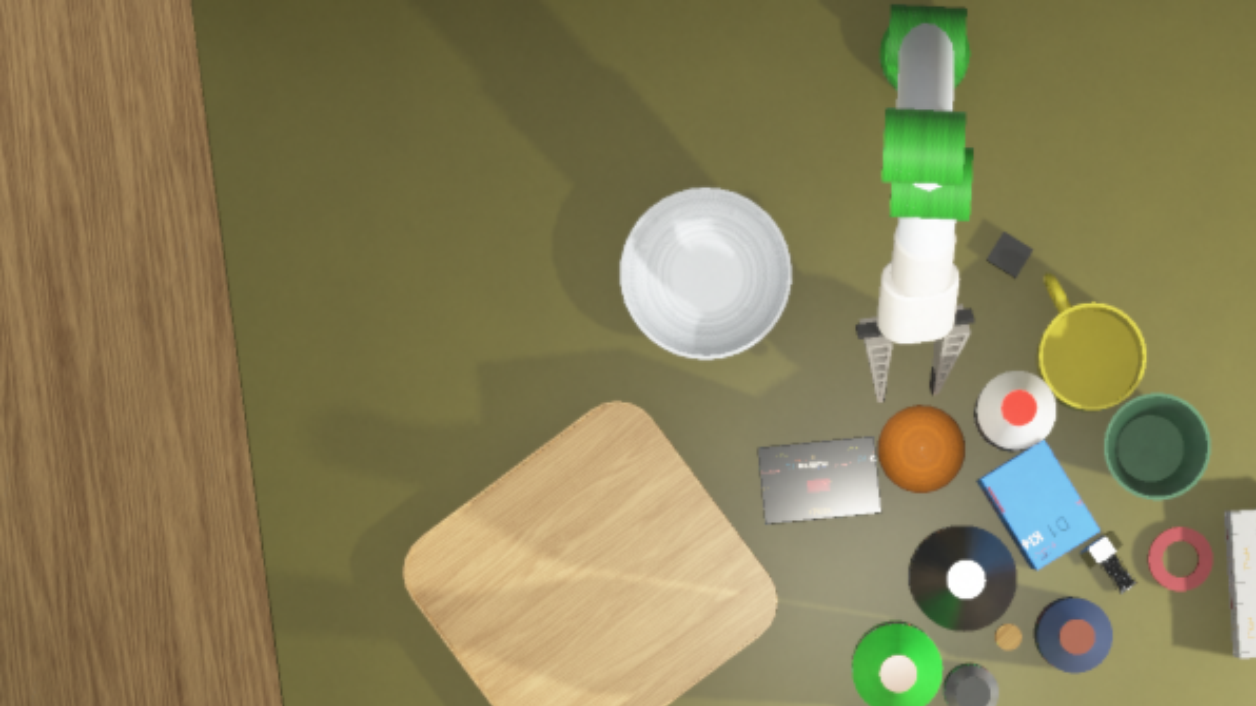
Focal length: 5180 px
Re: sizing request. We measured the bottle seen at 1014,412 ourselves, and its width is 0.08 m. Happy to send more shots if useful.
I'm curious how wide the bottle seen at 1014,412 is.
0.08 m
